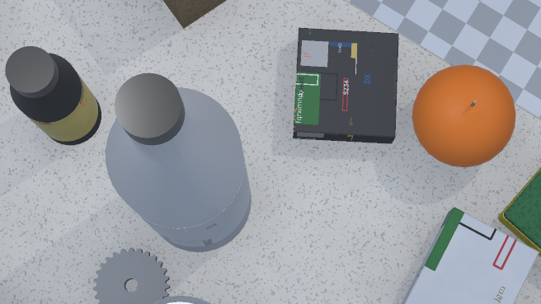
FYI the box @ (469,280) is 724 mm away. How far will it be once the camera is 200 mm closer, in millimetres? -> It works out to 524 mm.
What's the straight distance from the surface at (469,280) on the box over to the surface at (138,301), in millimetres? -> Straight line: 236 mm.
